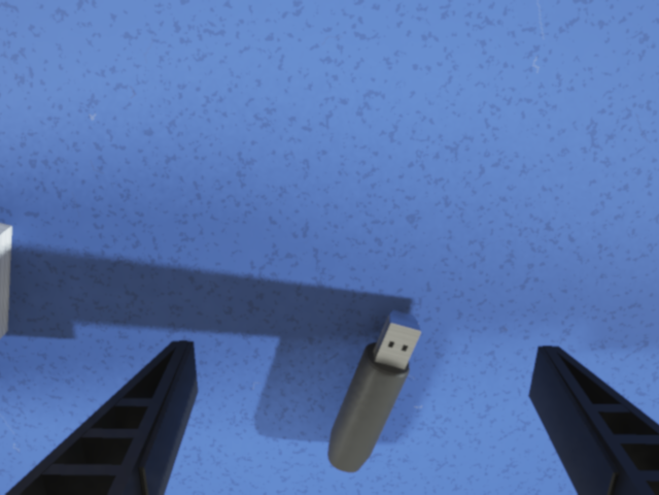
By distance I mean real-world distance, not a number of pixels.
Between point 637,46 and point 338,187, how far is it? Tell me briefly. Approximately 2.8 inches.
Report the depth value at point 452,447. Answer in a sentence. Its depth is about 6.6 inches.
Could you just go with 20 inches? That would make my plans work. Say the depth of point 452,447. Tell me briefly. Estimated at 6.6 inches.
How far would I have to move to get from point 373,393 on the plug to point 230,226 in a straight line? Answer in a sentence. The distance is about 2.2 inches.
